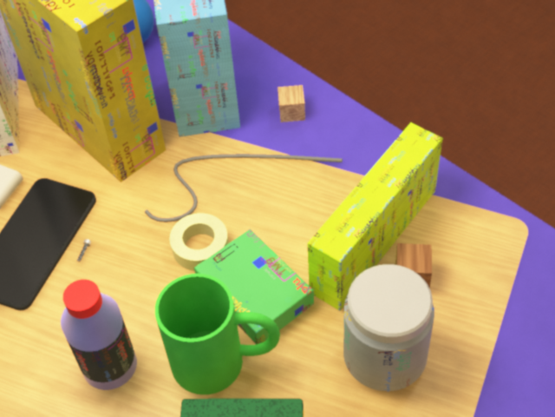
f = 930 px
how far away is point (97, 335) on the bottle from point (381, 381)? 25cm
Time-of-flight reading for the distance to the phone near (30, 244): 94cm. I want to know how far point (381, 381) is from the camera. 81cm
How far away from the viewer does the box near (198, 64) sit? 95cm
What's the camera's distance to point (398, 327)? 76cm
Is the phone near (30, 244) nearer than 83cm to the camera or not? no
